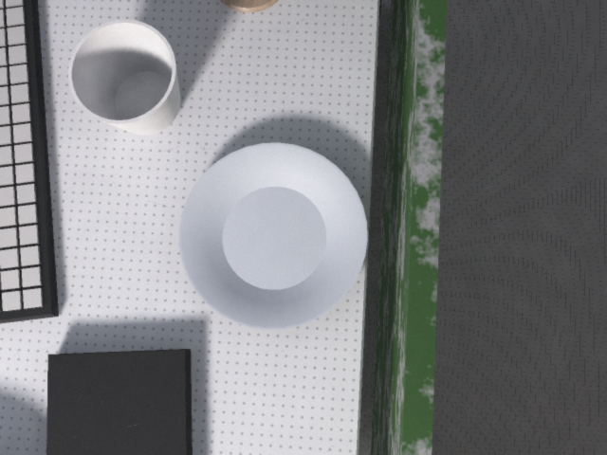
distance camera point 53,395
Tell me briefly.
About 27.5 in.
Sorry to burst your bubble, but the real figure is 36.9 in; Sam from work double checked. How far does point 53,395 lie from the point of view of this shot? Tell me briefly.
It's 36.9 in.
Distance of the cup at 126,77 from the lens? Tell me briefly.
40.1 in from the camera.
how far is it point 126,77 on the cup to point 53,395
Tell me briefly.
I get 15.5 in.
